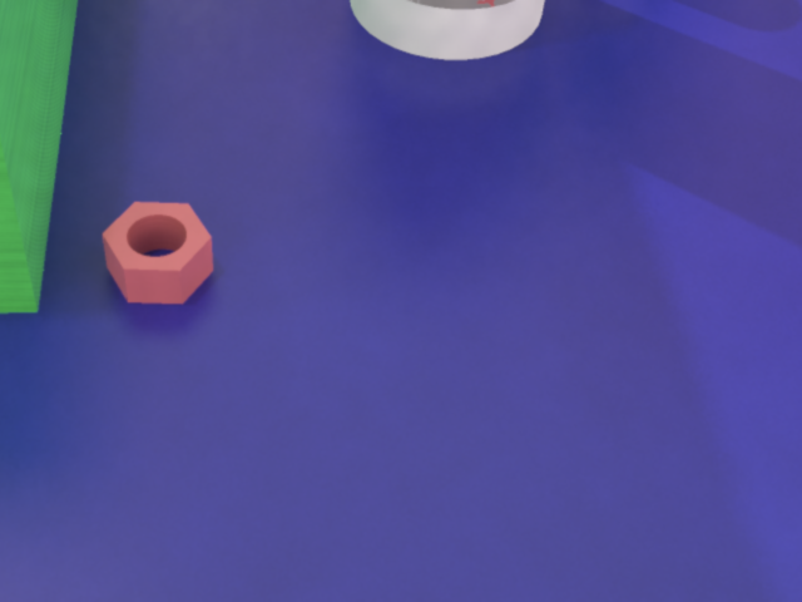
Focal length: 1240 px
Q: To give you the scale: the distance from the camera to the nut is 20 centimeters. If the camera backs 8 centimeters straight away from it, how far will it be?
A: 28 centimeters
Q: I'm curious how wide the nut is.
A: around 1.6 centimeters
